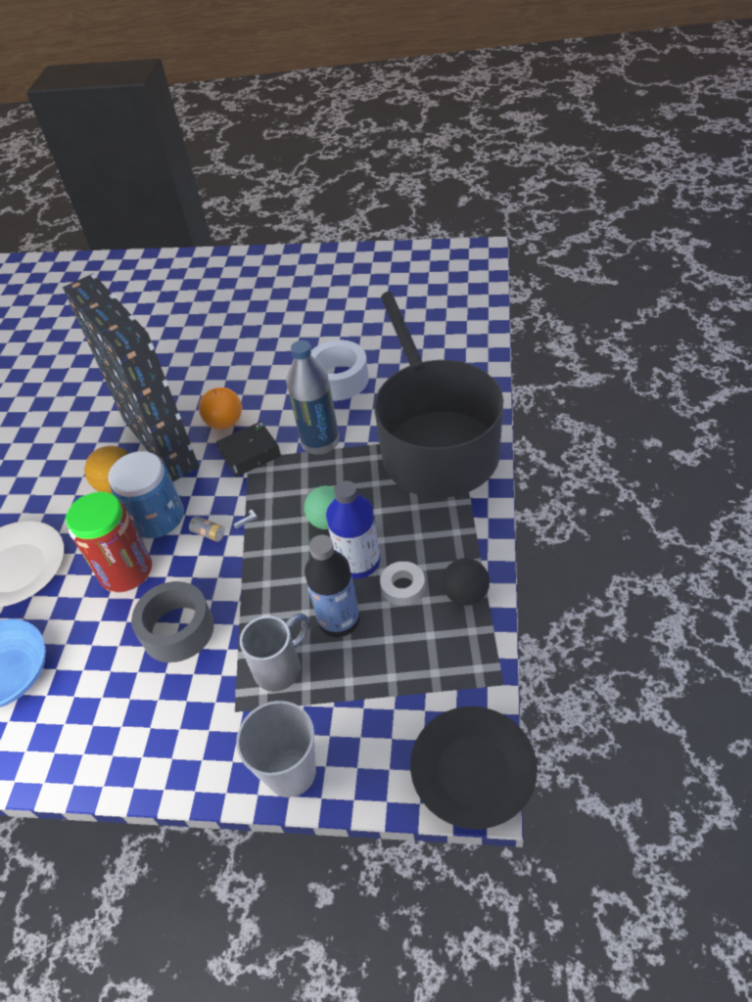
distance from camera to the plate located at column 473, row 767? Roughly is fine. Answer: 101 cm.
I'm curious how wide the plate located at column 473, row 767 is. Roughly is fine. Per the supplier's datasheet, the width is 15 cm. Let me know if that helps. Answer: 15 cm.
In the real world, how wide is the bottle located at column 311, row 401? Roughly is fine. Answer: 6 cm.
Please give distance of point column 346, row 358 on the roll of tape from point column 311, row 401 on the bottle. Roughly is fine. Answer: 24 cm.
